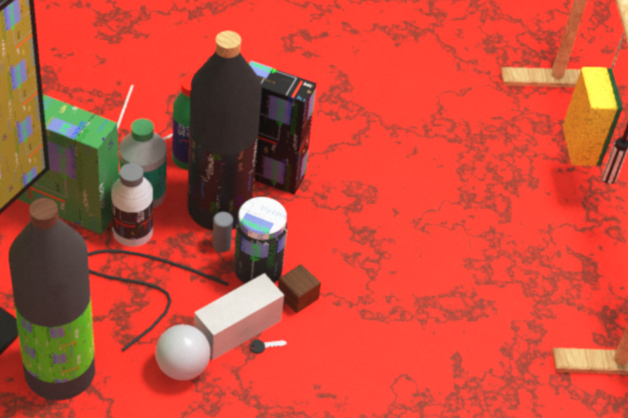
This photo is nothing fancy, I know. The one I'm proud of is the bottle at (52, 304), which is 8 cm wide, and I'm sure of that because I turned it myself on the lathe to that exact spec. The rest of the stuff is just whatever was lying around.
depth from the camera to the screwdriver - 157 cm
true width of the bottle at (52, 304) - 8 cm
